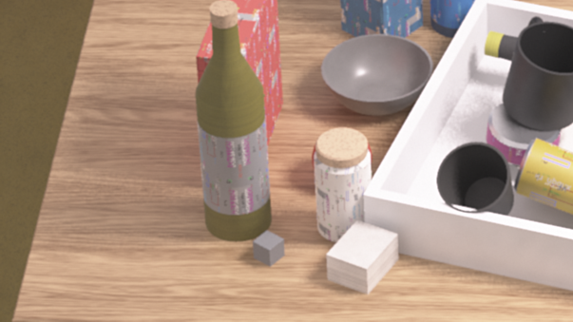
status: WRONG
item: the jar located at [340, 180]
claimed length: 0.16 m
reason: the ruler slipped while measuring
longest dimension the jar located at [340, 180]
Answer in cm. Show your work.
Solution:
Depth ≈ 374.4 cm
Edge pixels: (340, 127), (345, 232)
Apparent size = sqrt((345 - 340)^2 + (232 - 127)^2) = 105 px
Focal length ≈ 3340 px
Physical size = depth * apparent size / focal length = 374.4 * 105 / 3340 = 11.8 cm
